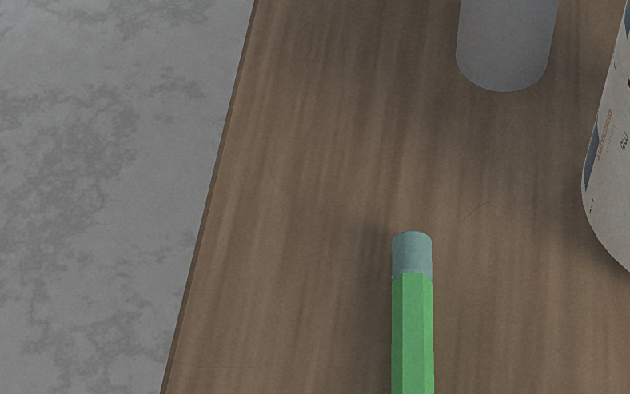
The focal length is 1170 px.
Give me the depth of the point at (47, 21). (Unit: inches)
63.3 in

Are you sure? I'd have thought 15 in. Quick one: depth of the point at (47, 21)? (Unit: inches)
63.3 in

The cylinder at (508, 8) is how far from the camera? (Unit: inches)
12.6 in

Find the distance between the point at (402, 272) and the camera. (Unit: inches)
12 in

